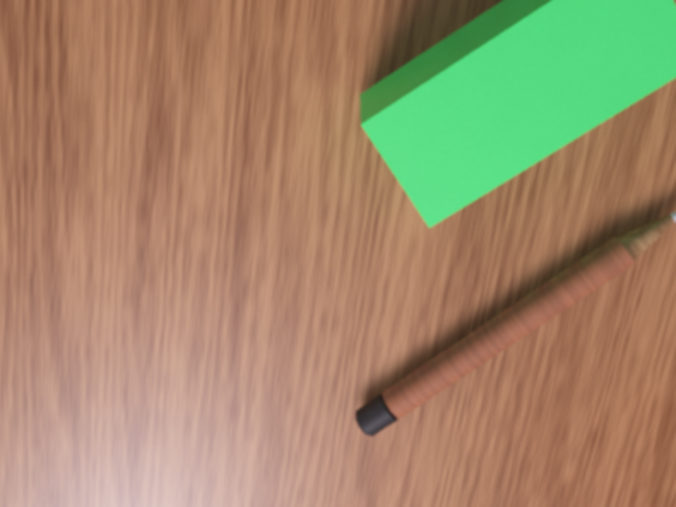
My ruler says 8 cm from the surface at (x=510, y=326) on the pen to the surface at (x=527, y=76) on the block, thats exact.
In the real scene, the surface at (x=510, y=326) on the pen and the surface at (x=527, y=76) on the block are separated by 8 cm, point to point.
